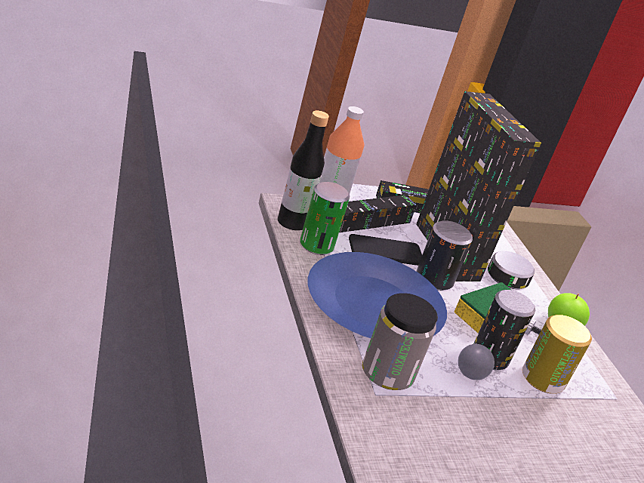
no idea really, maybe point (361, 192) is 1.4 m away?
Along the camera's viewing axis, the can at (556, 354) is 1.23 m out.
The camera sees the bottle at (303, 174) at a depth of 1.44 m.
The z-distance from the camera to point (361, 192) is 1.69 m.
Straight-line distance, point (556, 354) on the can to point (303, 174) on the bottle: 0.54 m.
